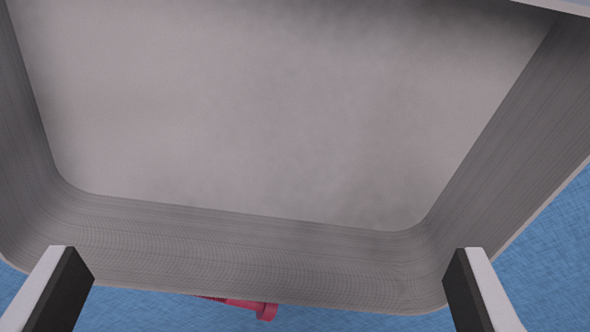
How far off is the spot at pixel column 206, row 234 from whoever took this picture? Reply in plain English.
About 224 mm.
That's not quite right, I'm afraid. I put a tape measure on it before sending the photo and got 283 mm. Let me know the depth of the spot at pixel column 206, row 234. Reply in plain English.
Depth: 283 mm.
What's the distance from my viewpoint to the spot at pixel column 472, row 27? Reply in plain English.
202 mm.
